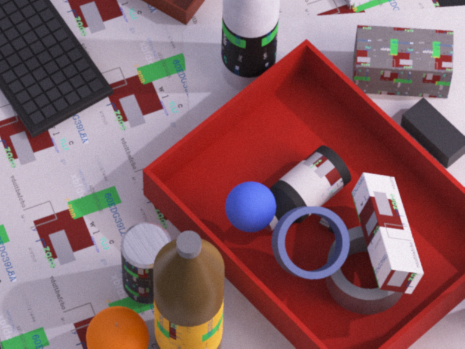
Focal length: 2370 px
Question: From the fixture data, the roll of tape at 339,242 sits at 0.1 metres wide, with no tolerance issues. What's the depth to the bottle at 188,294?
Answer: 2.9 metres

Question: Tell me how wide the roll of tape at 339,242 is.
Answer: 0.1 metres

